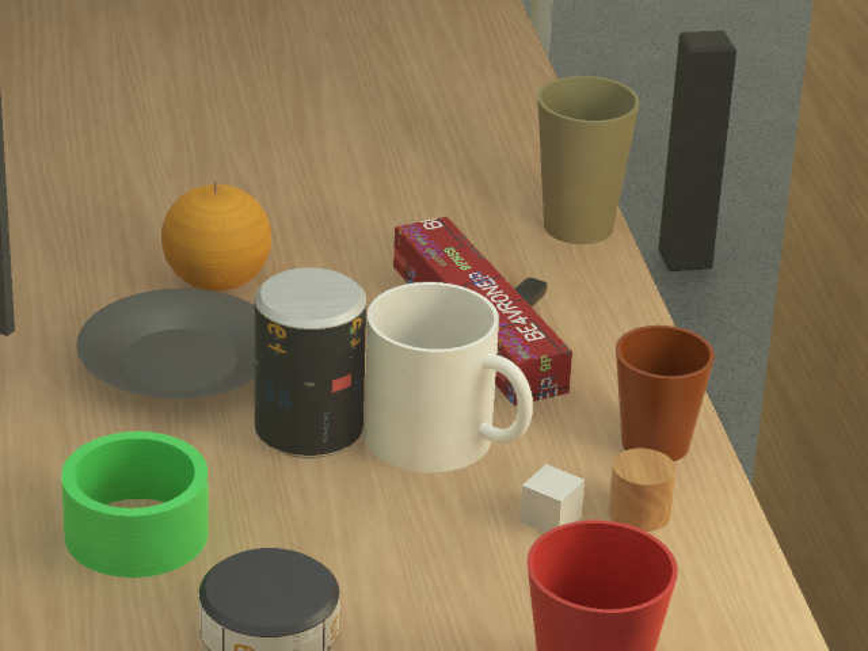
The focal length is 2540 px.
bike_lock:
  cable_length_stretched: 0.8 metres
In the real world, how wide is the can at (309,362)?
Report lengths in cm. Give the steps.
Depth: about 168.9 cm
Opposite edges: (255, 362), (364, 362)
Span in the image = 364 - 255 = 109 px
True span = depth * span in the image / focal length = 168.9 * 109 / 2540 = 7.2 cm
